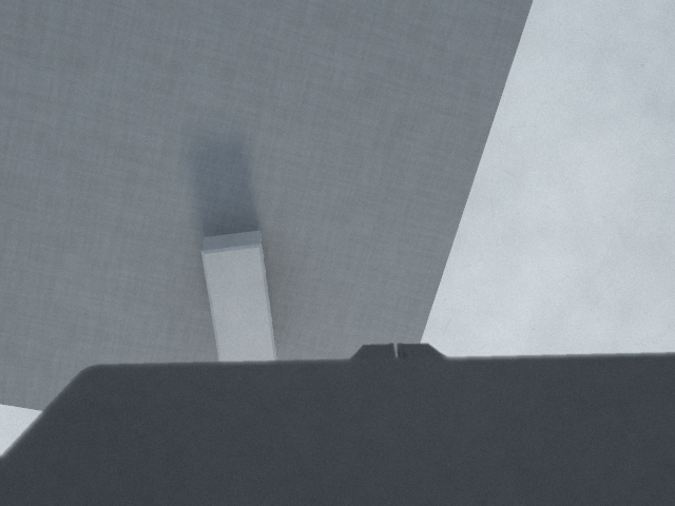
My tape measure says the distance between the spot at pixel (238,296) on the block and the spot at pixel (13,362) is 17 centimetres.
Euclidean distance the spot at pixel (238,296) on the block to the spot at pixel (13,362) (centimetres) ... 17
